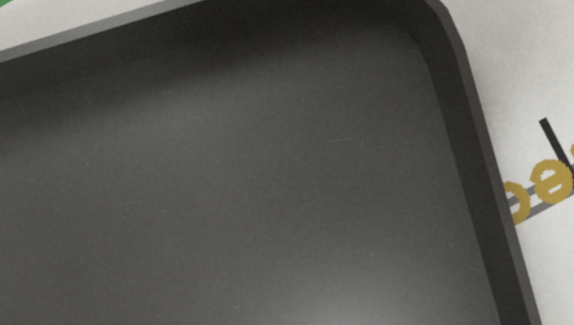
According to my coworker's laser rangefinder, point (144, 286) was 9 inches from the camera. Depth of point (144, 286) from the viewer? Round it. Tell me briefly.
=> The camera depth at point (144, 286) is 9 inches.
